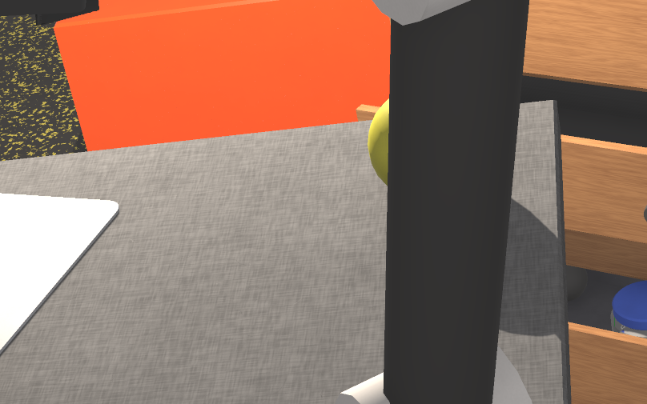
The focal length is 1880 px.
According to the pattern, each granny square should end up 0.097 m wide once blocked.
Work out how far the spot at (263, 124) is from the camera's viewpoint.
2.596 m
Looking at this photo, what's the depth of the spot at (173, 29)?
2.529 m
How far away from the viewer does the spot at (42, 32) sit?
3.632 m
